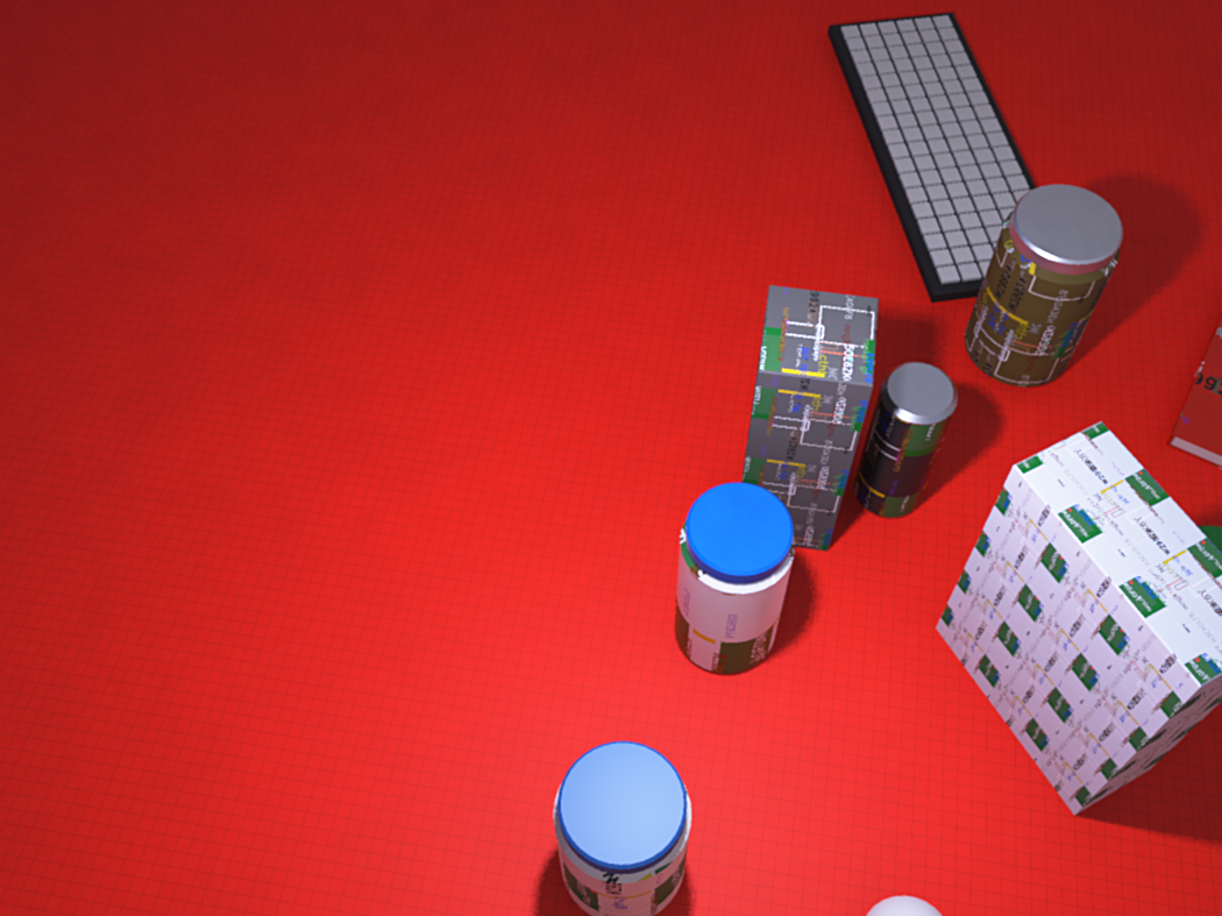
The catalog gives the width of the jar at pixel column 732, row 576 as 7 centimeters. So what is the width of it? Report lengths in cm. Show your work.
Actual size = 7.0 cm (given)
No estimate is needed, so the answer is 7.0 cm.
